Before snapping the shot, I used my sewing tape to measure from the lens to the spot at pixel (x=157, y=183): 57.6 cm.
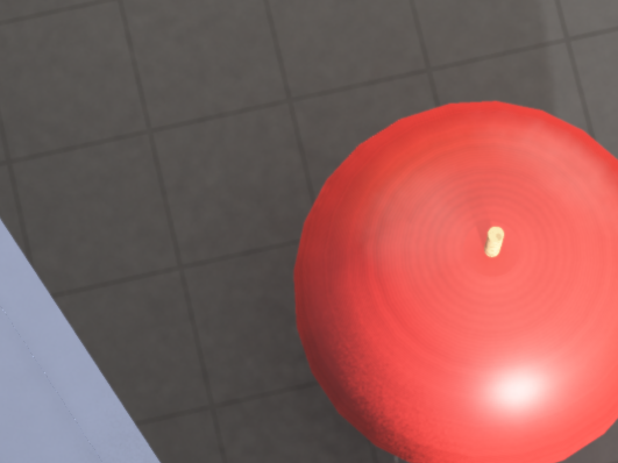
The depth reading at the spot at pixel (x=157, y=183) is 57.6 cm.
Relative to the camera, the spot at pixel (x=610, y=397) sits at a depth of 52.5 cm.
